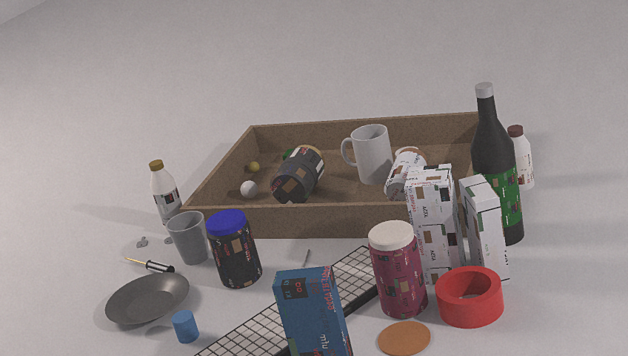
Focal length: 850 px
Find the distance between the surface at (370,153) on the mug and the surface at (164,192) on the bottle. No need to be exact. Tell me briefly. 45 cm
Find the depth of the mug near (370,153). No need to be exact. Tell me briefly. Somewhere near 182 cm.
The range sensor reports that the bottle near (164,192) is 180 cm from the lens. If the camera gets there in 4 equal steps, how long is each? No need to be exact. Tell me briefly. Going by the figure you gave, it's 45 cm.
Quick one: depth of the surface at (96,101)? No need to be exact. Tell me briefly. Depth: 274 cm.
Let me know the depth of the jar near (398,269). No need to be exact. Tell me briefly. That's 135 cm.
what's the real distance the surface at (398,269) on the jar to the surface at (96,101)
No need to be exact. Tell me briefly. I get 167 cm.
